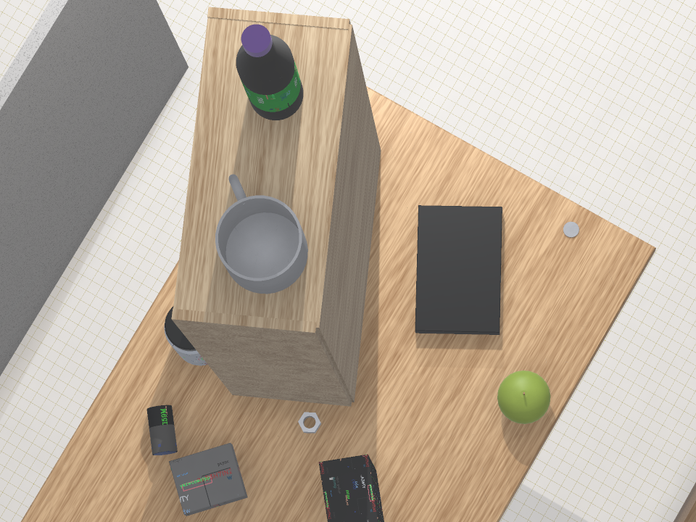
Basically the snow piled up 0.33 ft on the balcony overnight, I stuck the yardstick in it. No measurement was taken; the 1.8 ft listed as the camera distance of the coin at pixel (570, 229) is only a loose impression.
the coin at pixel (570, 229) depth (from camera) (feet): 11.5
